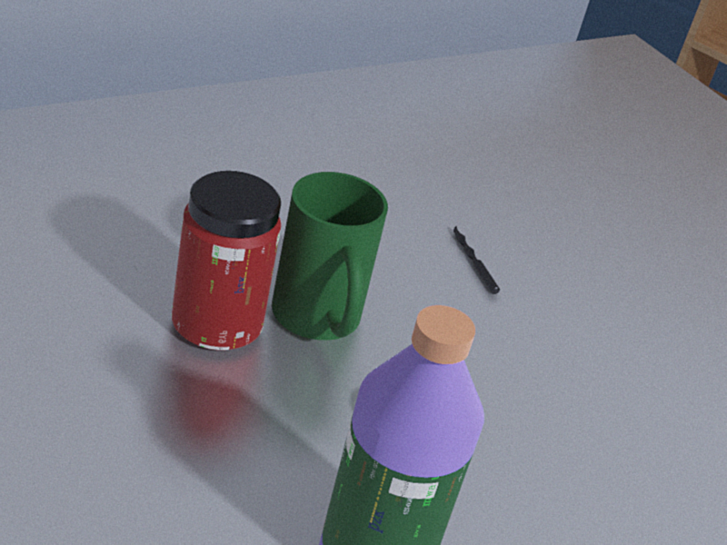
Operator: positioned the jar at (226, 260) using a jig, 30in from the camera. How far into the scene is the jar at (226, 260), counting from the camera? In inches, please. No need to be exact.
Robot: 30in
